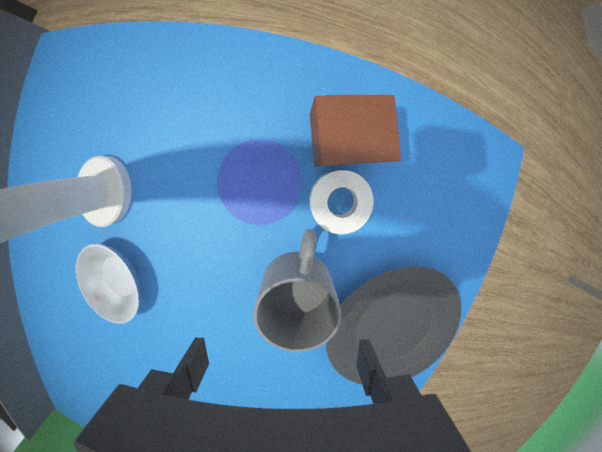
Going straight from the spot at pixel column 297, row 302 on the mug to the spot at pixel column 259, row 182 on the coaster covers 14.9 cm.
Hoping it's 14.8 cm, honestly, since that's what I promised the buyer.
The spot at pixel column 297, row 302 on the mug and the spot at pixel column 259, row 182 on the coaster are 14.9 cm apart.
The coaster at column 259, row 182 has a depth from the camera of 27.5 cm.
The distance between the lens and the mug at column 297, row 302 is 30.6 cm.
